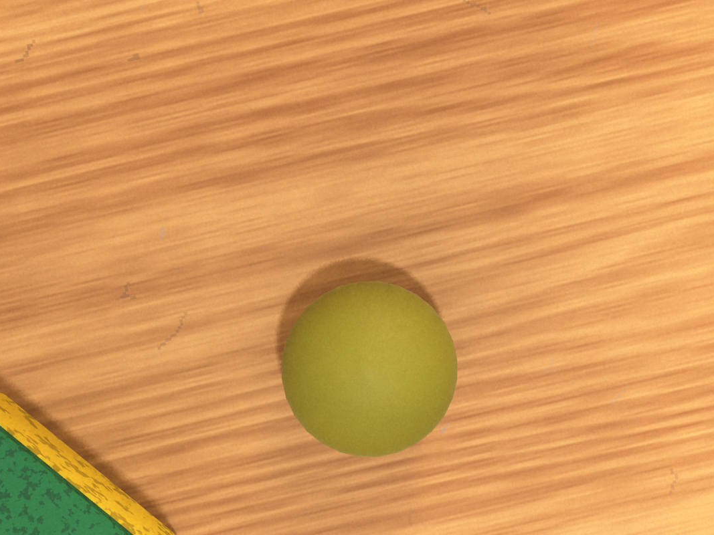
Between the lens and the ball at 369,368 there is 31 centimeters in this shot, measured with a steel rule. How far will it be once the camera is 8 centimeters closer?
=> 23 centimeters.
